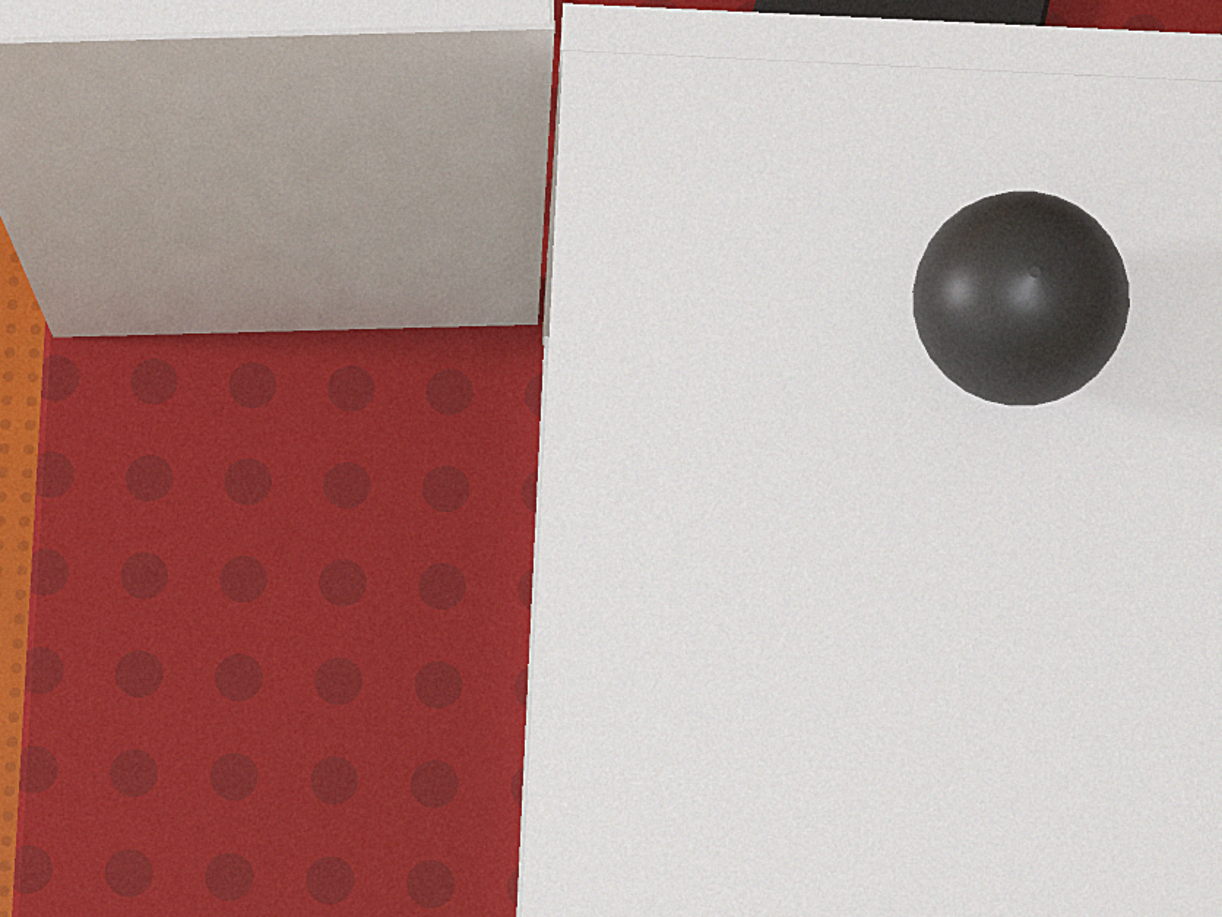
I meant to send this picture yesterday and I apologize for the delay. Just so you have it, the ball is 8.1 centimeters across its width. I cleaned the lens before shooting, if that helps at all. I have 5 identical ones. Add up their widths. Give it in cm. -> 40.5 cm
